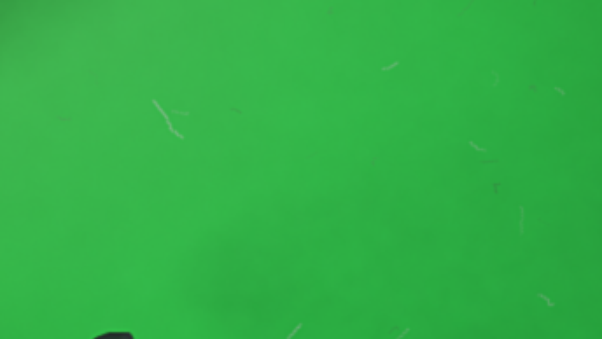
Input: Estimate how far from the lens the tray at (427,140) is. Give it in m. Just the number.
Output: 0.147
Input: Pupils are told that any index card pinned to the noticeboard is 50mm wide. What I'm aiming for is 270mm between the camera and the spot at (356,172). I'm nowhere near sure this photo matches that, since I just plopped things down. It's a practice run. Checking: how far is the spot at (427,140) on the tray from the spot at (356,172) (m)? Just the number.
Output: 0.013
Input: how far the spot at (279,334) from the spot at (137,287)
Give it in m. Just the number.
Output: 0.026
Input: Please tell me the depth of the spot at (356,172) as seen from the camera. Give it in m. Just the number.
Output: 0.15
